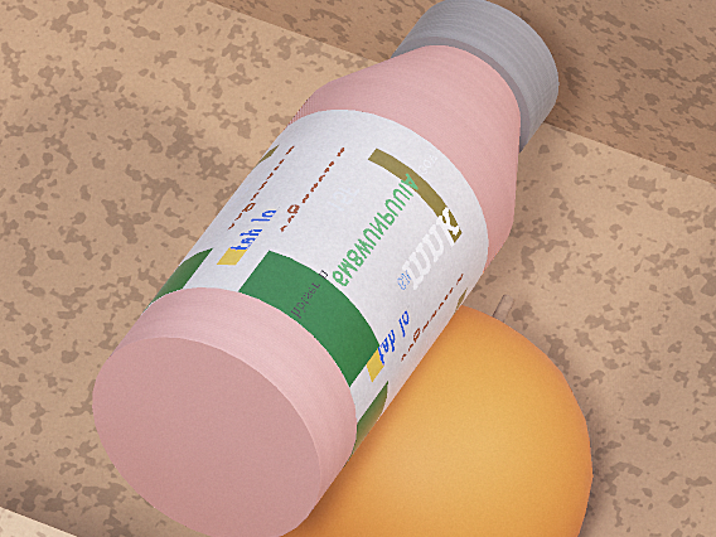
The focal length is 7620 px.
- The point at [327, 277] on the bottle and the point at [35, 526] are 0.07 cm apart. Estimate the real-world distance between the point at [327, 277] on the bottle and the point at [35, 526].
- Roughly 0.07m. The 0.07 cm figure must have the wrong number or unit.
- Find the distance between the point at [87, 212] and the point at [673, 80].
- Around 0.12m, point to point.
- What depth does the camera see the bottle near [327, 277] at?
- Estimated at 1.35m.
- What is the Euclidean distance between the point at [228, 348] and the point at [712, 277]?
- 0.17m or so.
